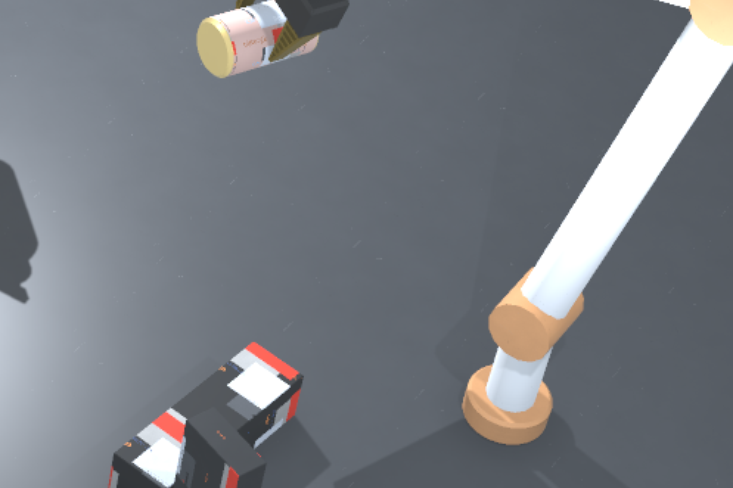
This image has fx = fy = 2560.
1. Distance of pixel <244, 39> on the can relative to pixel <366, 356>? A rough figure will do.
0.4 m
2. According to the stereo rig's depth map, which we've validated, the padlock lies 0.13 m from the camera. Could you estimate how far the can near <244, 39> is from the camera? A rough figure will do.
2.7 m
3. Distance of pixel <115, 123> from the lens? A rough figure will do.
3.1 m
